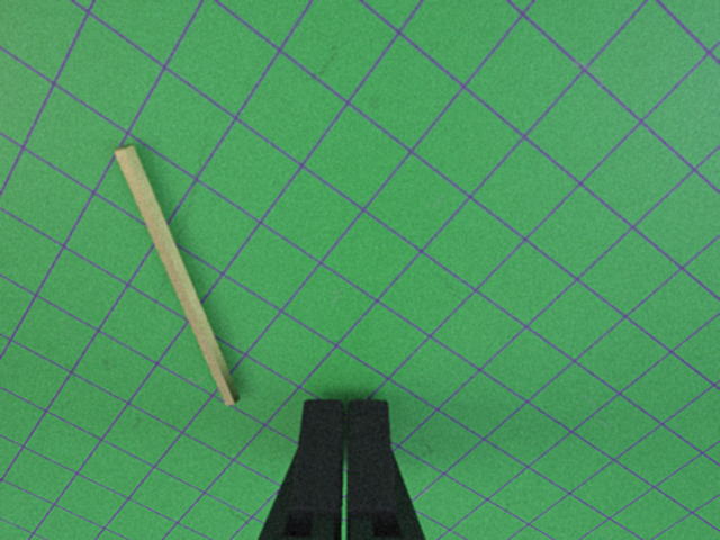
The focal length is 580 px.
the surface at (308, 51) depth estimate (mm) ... 85
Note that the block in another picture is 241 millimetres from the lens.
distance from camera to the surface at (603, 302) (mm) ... 103
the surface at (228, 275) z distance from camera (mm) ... 102
